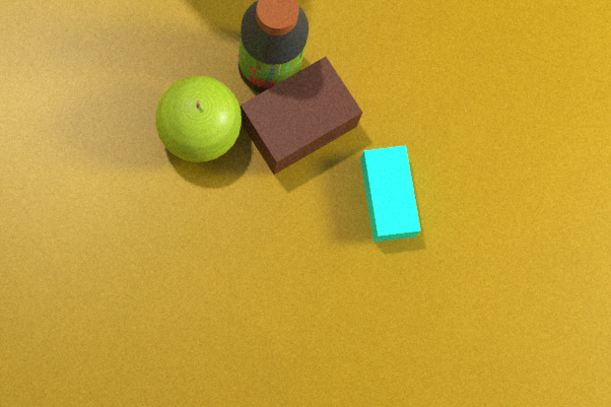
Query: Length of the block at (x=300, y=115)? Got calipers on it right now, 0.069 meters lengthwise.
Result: According to the information above, 0.069 meters.
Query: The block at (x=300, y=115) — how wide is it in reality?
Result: 0.048 meters
